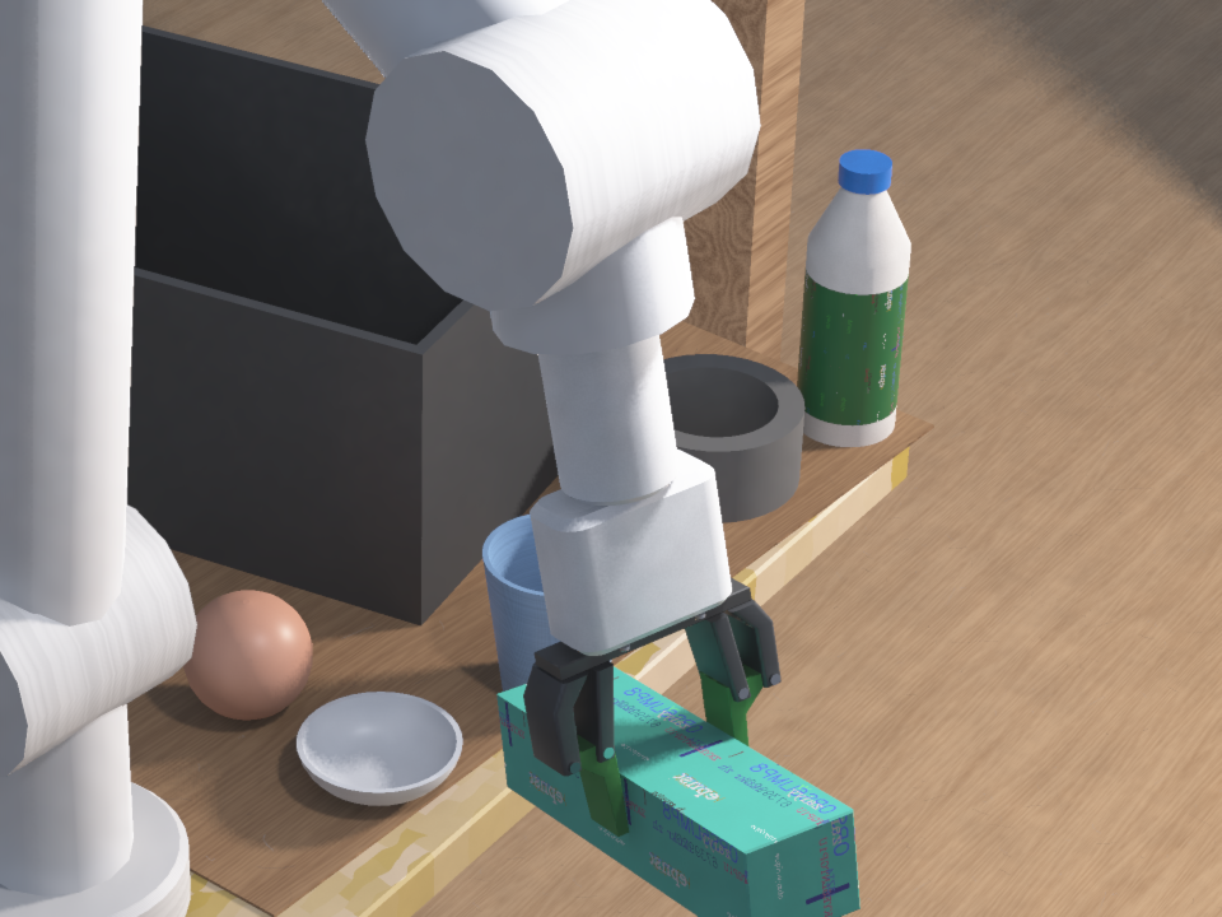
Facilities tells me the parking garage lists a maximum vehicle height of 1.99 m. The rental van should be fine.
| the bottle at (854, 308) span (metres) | 0.18 |
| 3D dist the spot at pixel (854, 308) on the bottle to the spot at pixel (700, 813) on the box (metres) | 0.75 |
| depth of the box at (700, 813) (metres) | 1.29 |
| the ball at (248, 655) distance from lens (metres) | 1.76 |
